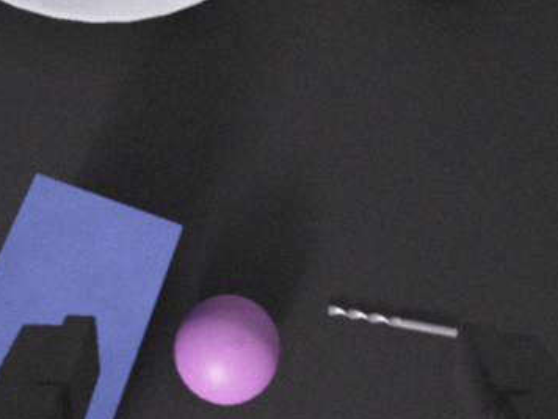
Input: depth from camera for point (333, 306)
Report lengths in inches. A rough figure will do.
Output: About 11 in.
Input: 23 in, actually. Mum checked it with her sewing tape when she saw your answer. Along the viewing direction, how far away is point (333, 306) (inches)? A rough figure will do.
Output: 23 in.
